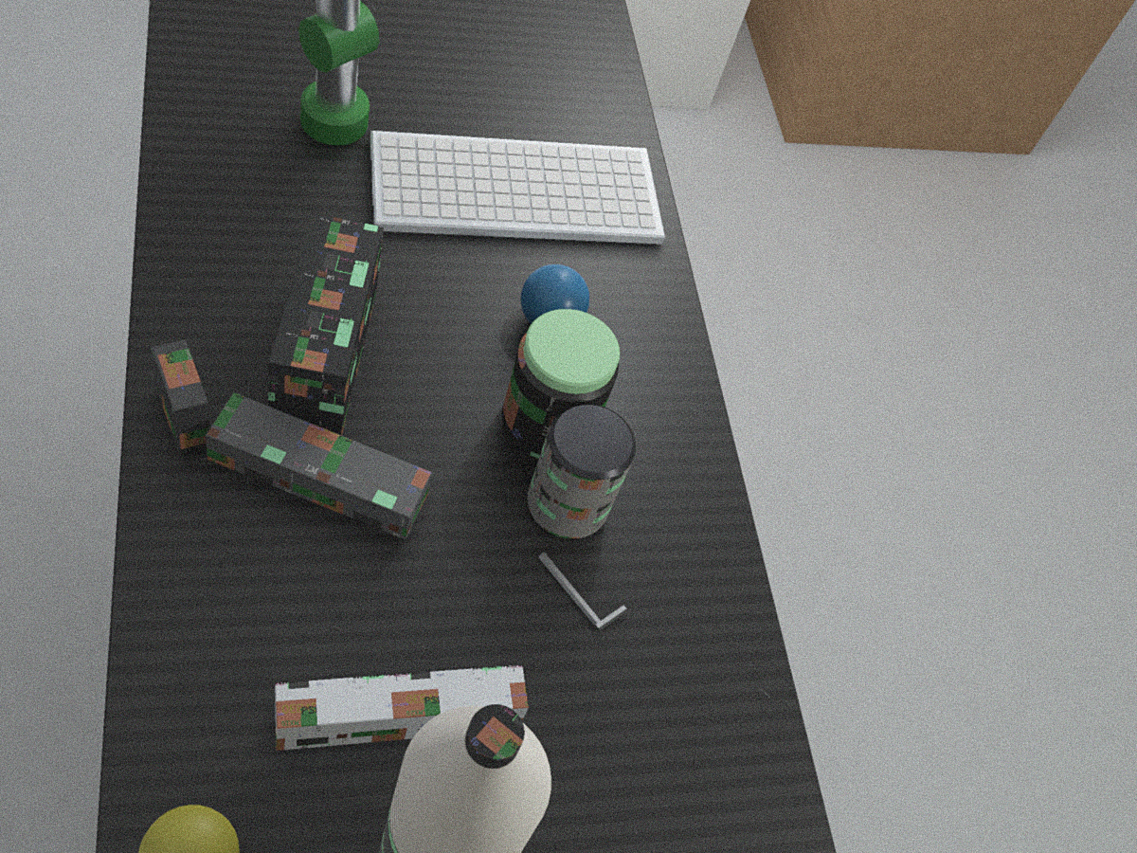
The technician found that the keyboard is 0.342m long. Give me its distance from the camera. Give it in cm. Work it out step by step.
True size = 34.2 cm, as given
Edge pixels: (372, 180), (655, 194)
Apparent size = sqrt((655 - 372)**2 + (194 - 180)**2) = 283 px
Focal length ~ 1240 px
Depth = focal length * true size / apparent size = 1240 * 34.2 / 283 = 149.9 cm
